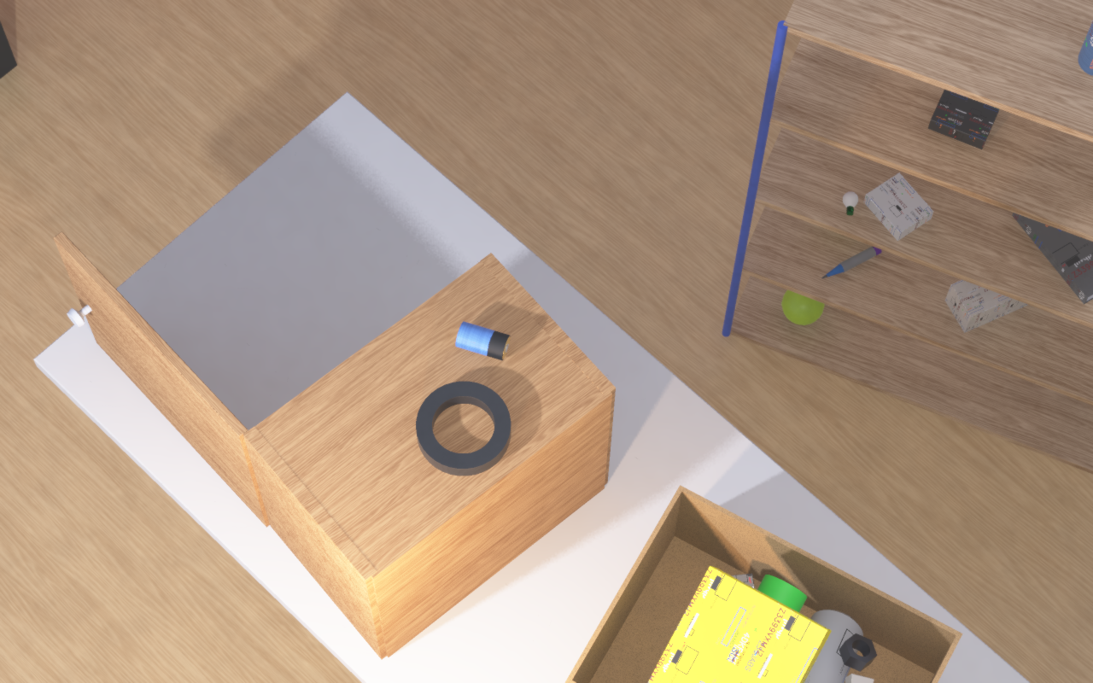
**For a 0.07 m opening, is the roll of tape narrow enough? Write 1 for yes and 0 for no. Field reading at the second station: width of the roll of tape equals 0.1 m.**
0

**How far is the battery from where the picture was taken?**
2.43 m

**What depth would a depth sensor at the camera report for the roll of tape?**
2.41 m

